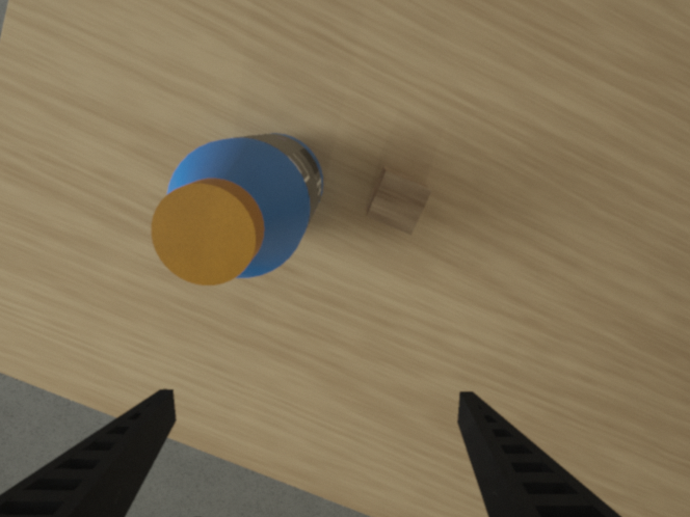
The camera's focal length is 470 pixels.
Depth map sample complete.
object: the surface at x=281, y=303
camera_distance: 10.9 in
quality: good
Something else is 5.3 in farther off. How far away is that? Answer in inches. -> 16.2 in
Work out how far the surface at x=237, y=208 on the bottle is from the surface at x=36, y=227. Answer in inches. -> About 7.8 in
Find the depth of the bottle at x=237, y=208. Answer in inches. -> About 5.2 in
